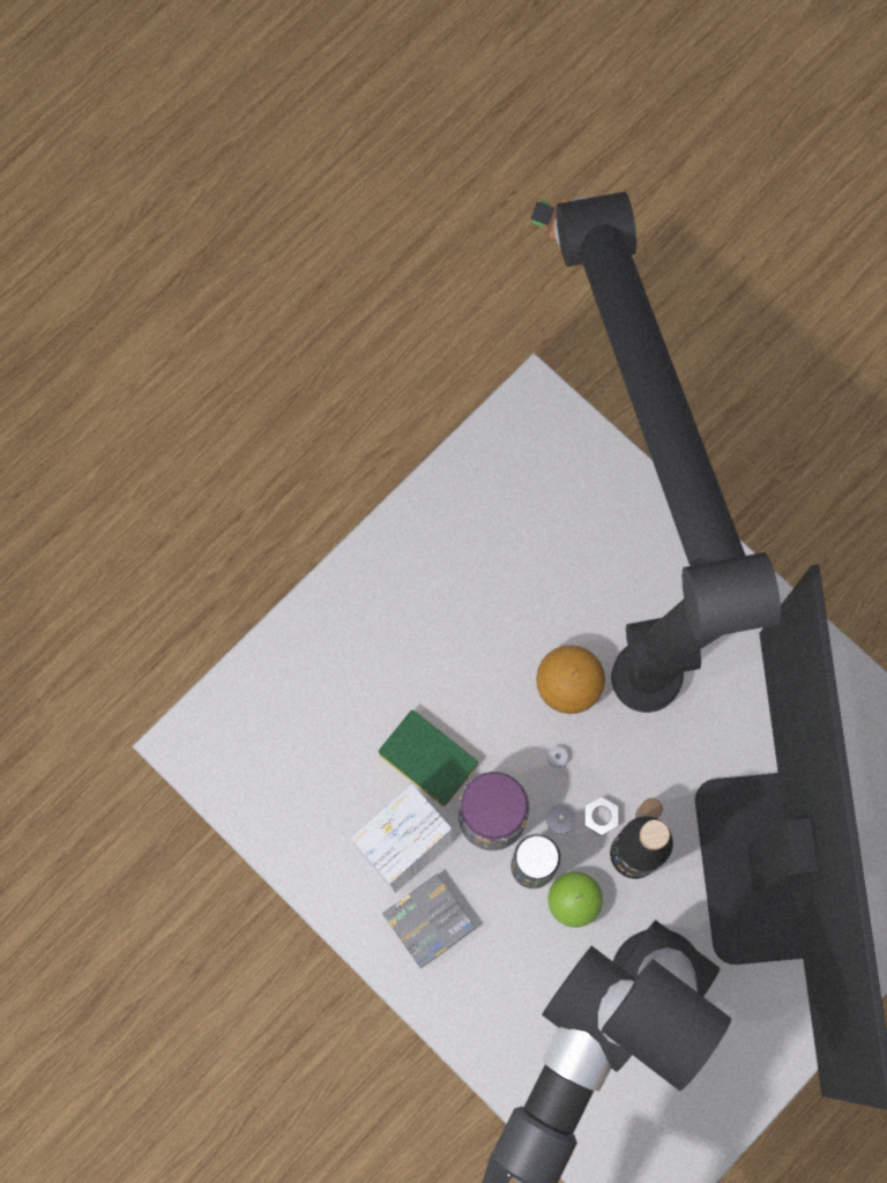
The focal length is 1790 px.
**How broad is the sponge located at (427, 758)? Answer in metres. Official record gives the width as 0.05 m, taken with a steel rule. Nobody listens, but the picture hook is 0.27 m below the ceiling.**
0.05

